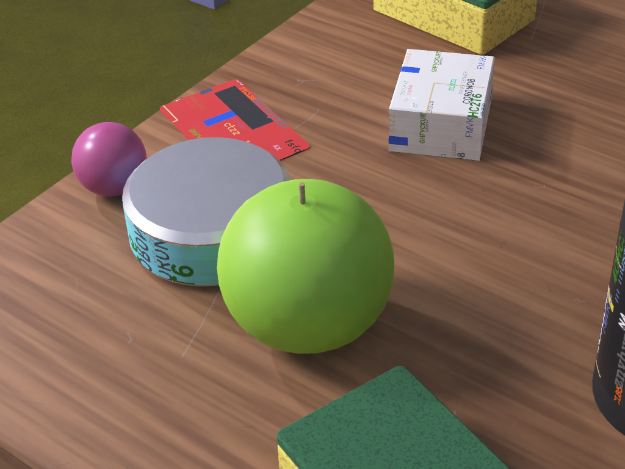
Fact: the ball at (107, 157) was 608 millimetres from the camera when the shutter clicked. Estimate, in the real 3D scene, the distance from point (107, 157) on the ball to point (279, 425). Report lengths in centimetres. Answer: 18.2
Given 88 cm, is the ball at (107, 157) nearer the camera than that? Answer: Yes.
